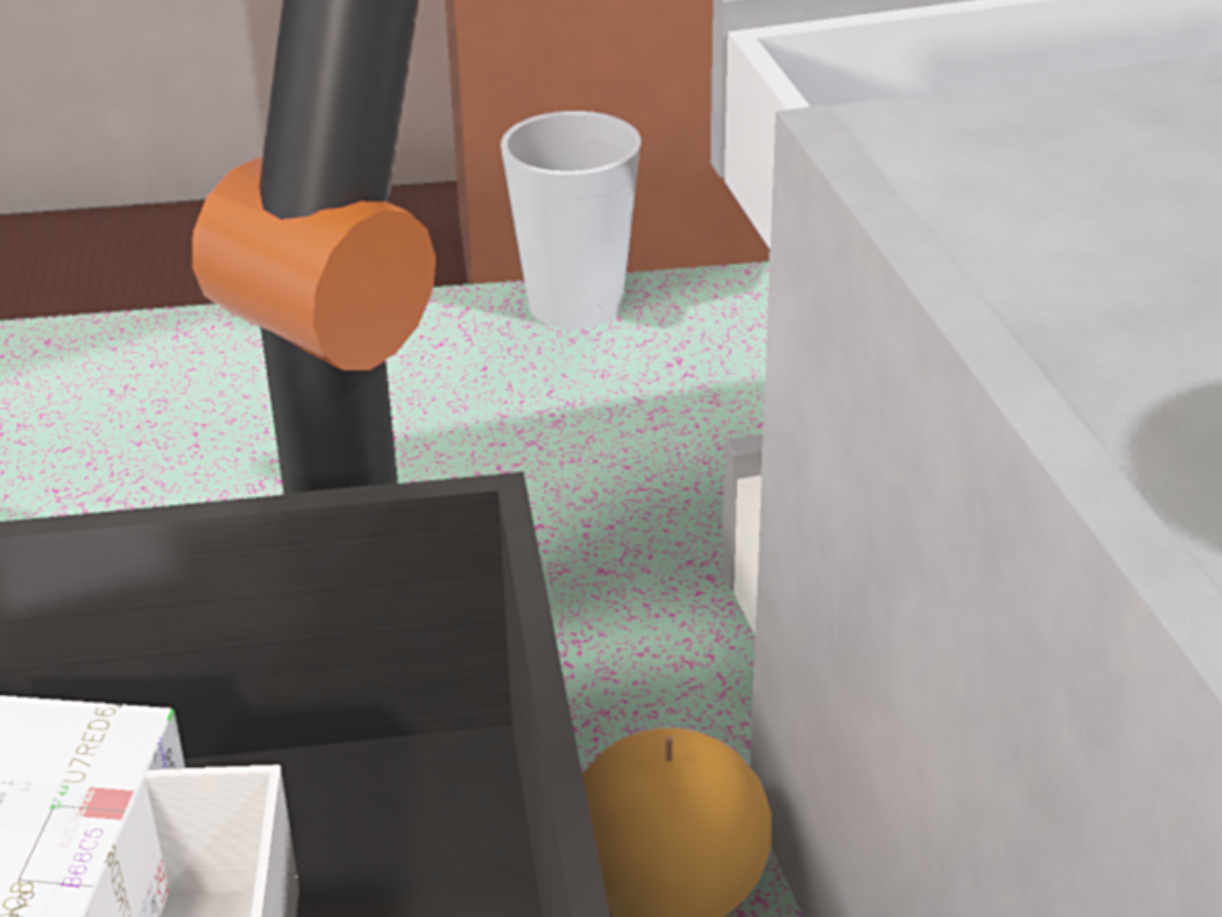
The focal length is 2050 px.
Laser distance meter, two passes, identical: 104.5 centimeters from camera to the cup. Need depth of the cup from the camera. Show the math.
Depth ≈ 104.5 cm (your figure)
There's nothing to calculate: the depth is 104.5 cm.
